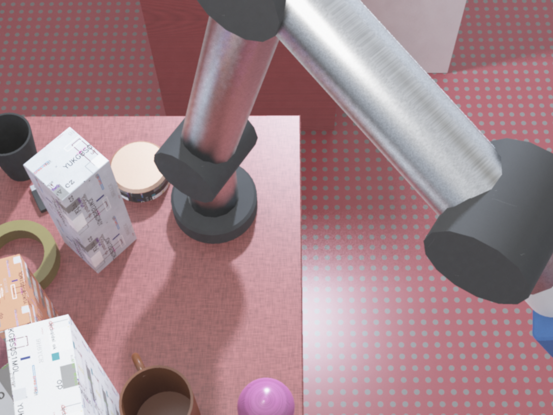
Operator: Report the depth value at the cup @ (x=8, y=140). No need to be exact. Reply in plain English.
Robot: Along the camera's viewing axis, the cup @ (x=8, y=140) is 48 inches out.
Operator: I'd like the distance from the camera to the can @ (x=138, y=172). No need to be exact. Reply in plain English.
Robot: Seen from the camera, the can @ (x=138, y=172) lies at a depth of 47 inches.
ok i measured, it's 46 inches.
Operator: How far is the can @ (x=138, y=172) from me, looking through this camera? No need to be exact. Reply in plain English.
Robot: The distance between the lens and the can @ (x=138, y=172) is 46 inches.
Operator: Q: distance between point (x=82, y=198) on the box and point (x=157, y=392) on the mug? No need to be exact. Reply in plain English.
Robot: As the crow flies, point (x=82, y=198) on the box to point (x=157, y=392) on the mug is 10 inches.
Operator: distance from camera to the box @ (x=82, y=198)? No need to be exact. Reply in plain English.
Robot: The distance from the camera to the box @ (x=82, y=198) is 39 inches.
